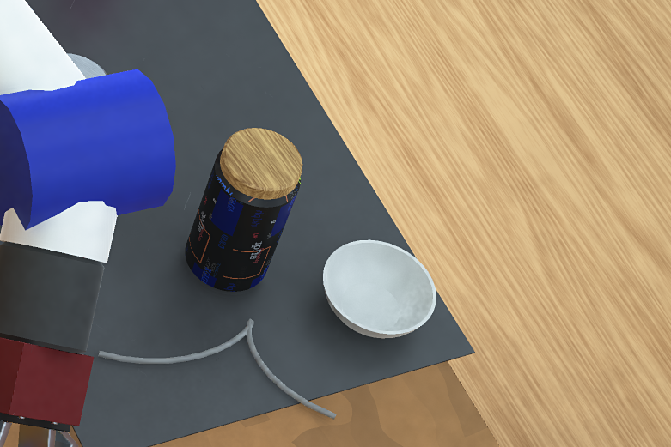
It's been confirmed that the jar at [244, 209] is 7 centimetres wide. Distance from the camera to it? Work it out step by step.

Real span = 7.0 cm (as stated)
Edges: (203, 195), (285, 224)
Apparent span = √((285 - 203)² + (224 - 195)²) = 87 px
Focal length ≈ 2480 px
Depth = focal length × real span / apparent span = 2480 × 7.0 / 87 = 199.5 cm
